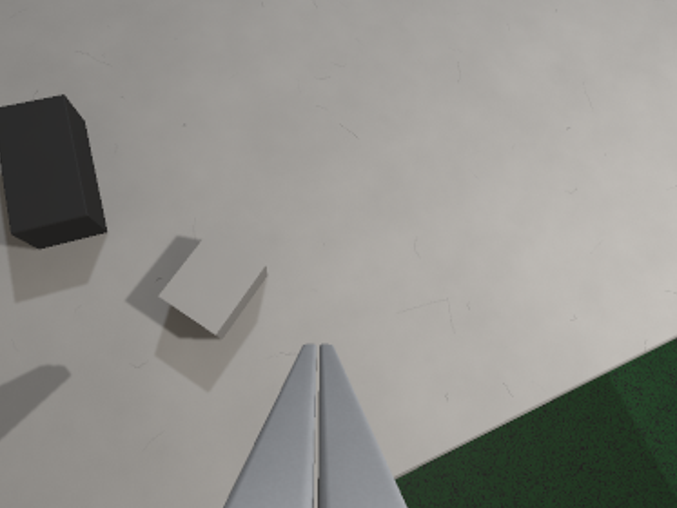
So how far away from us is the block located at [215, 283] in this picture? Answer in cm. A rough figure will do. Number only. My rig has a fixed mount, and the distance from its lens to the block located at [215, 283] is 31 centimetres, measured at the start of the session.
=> 31
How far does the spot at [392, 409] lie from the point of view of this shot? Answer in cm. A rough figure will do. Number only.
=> 33
